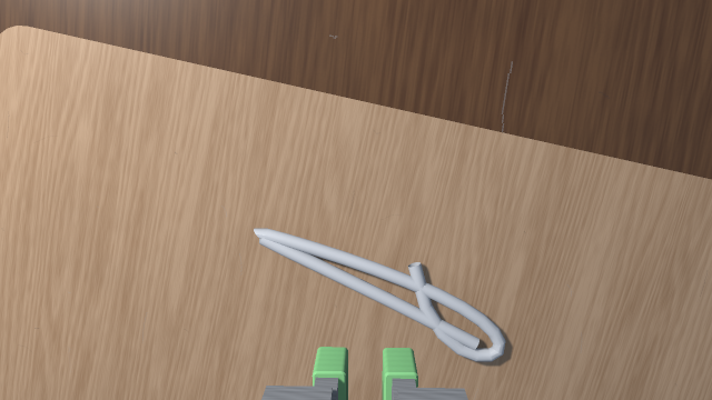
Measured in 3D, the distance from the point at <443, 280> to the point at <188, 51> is 6.1 inches.
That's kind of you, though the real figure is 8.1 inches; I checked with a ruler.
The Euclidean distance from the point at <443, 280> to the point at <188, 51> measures 8.1 inches.
